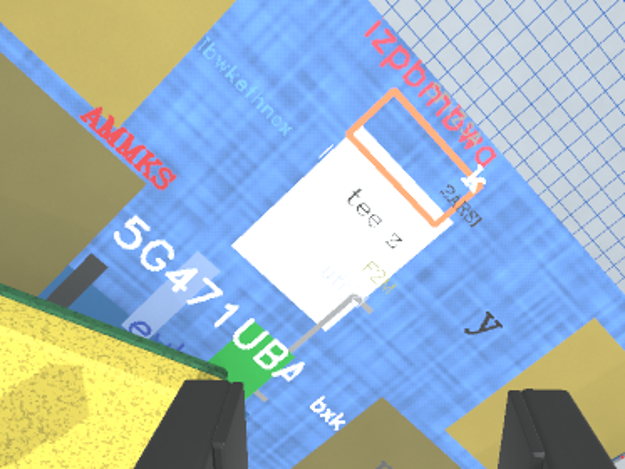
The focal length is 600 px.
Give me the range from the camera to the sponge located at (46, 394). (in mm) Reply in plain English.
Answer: That's 207 mm.
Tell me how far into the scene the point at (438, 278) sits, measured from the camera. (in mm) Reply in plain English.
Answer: Estimated at 214 mm.
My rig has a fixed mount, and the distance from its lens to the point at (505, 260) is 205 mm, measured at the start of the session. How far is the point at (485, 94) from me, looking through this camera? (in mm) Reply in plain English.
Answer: Depth: 830 mm.
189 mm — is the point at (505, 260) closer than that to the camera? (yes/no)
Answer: no
